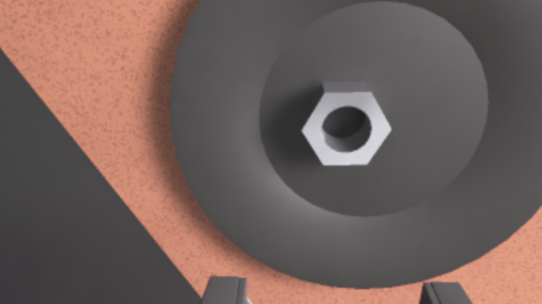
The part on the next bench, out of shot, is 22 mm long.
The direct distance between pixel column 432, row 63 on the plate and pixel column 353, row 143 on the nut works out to 57 mm.
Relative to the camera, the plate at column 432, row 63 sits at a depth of 223 mm.
